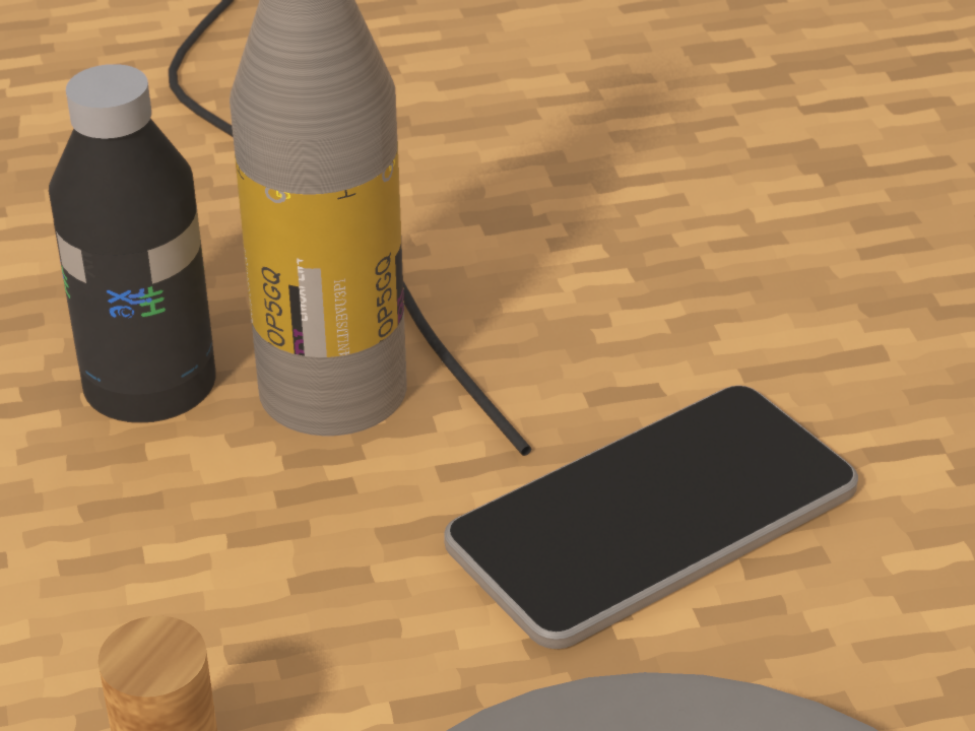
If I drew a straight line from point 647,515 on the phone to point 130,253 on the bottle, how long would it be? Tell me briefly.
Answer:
Close to 214 mm.
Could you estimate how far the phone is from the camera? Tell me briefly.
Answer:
734 mm, roughly.
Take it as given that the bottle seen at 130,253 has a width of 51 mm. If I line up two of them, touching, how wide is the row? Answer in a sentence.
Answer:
It works out to 102 mm.
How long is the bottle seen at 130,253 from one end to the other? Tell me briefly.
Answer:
140 mm end to end.
